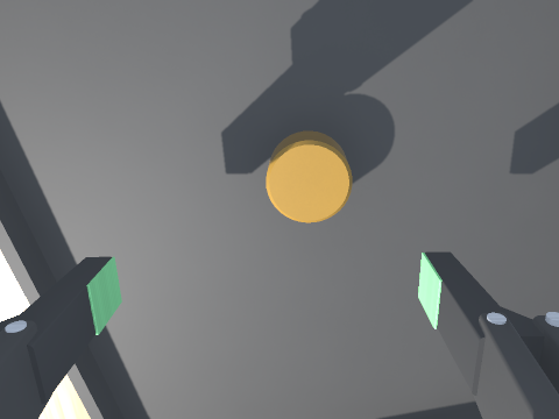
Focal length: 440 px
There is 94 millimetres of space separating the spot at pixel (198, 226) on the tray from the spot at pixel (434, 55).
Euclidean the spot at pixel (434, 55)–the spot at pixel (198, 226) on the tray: 94 millimetres
